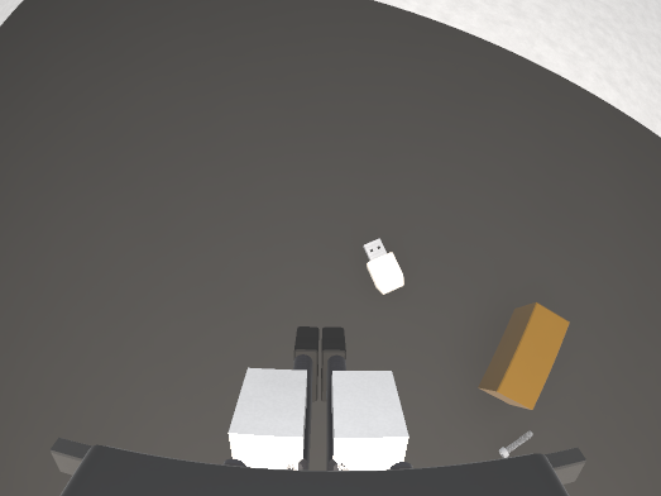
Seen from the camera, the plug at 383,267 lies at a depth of 252 mm.
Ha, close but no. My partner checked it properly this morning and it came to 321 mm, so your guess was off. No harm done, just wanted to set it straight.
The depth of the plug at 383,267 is 321 mm.
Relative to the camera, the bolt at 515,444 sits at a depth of 279 mm.
